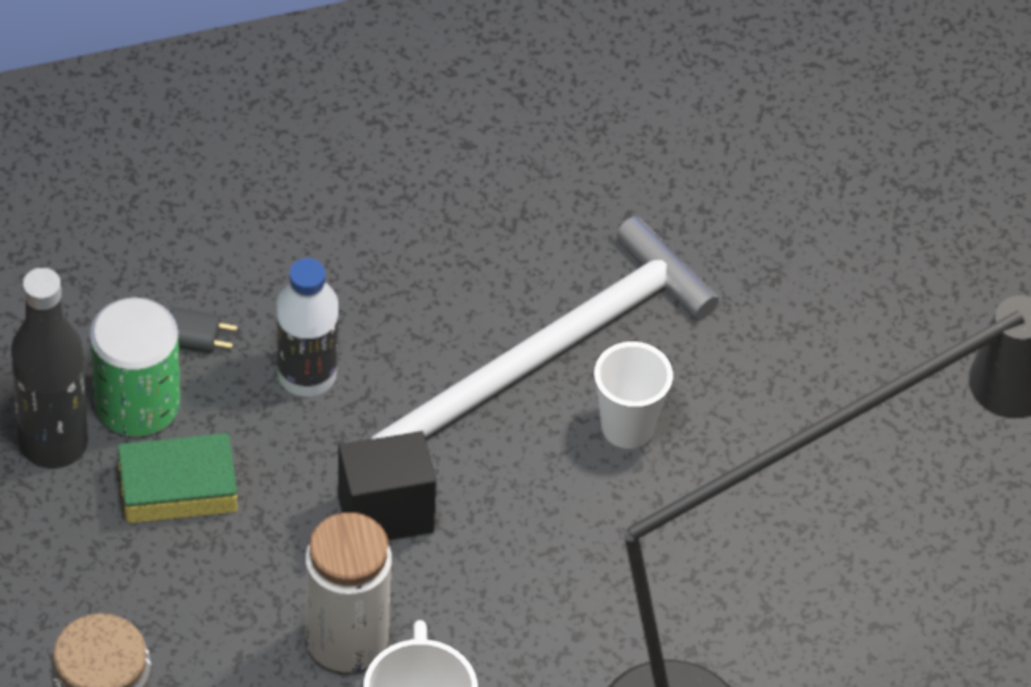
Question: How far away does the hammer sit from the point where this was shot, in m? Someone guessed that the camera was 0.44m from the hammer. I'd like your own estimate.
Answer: roughly 4.16m

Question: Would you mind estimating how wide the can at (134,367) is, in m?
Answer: roughly 0.07m

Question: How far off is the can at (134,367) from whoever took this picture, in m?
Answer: roughly 4.03m

